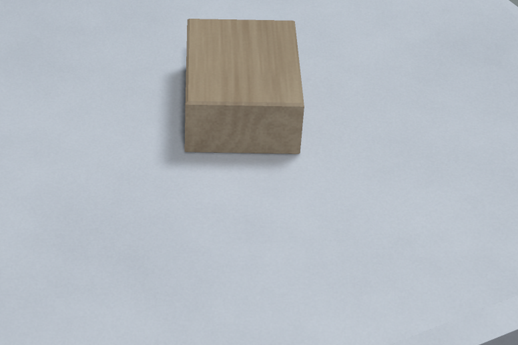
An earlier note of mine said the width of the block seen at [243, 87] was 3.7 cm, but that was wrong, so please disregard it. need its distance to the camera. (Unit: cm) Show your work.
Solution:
True span ≈ 3.3 cm
Opposite edges: (185, 85), (301, 87)
Span in pixels = √((301 - 185)² + (87 - 85)²) = 116 px
Focal length ≈ 1210 px
Depth = focal length · true span / span in pixels = 1210 · 3.3 / 116 = 34.4 cm
